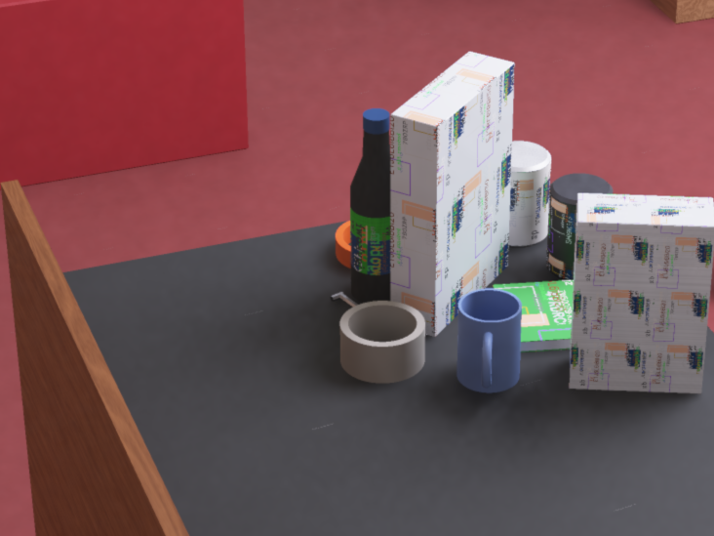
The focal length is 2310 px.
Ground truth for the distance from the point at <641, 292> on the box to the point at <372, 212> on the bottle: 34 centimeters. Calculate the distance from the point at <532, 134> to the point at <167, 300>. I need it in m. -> 2.11 m.
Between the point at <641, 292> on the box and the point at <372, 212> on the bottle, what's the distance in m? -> 0.34 m.
